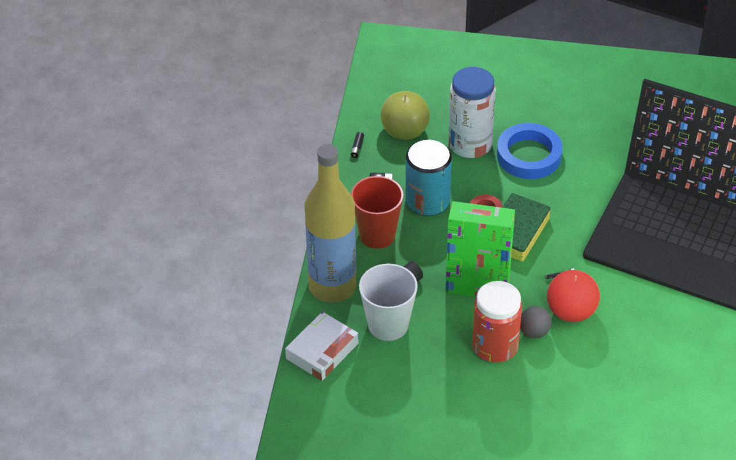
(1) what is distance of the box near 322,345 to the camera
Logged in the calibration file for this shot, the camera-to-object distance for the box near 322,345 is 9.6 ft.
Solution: 9.6 ft
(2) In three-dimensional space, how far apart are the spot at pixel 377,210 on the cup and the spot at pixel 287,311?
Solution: about 3.3 ft
